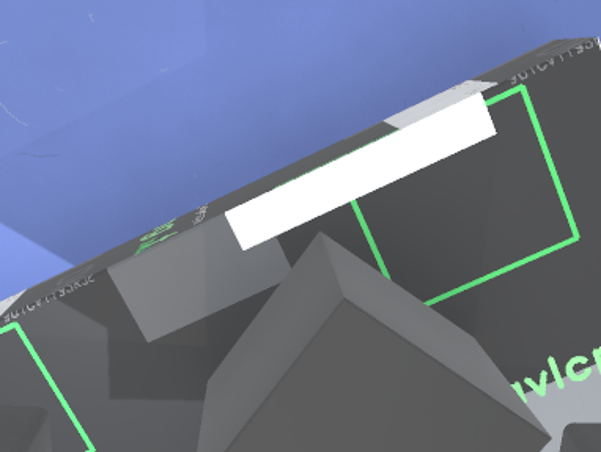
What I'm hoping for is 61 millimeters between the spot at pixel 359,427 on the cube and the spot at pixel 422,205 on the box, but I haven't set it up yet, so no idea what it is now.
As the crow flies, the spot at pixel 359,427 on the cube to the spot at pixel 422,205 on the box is 73 millimeters.
